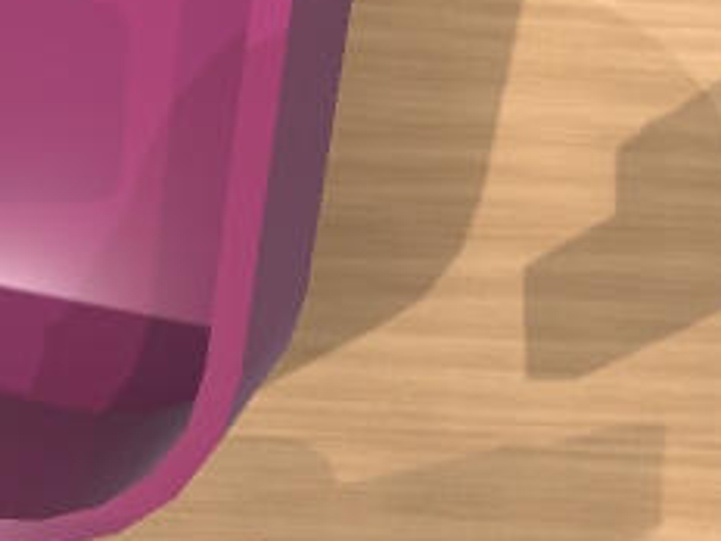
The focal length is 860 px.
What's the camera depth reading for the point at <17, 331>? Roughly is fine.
Roughly 6in from the viewpoint.
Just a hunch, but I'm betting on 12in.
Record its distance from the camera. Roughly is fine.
It's about 6in away.
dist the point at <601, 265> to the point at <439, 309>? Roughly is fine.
About 1in apart.
